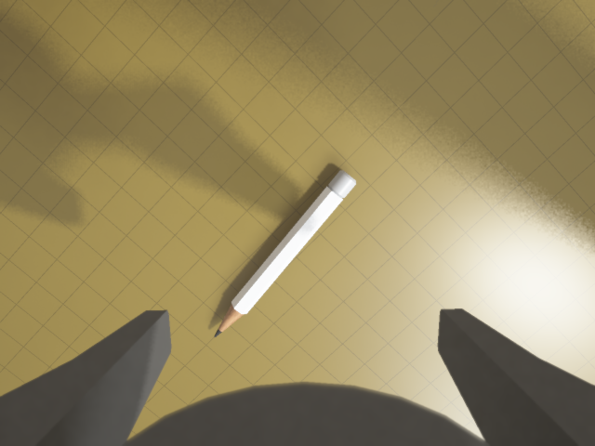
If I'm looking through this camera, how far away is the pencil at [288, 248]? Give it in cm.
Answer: Maybe 18.5 centimetres.
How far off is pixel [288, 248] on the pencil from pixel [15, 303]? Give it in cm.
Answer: About 13.4 centimetres.
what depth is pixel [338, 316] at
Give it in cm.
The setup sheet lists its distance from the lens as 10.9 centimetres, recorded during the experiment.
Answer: 10.9 centimetres, going by the figure you gave.
